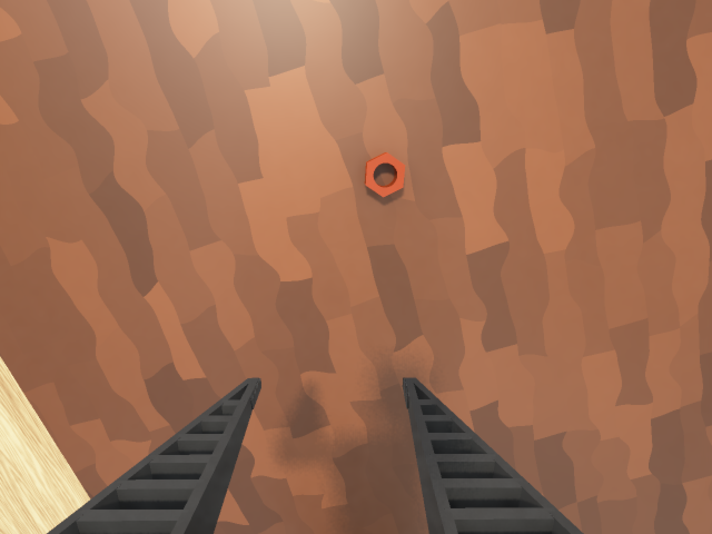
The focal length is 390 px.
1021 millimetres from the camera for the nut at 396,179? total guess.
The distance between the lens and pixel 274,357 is 316 millimetres.
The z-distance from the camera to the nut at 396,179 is 266 millimetres.
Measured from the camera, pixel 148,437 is 333 millimetres away.
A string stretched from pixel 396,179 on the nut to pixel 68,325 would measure 271 millimetres.
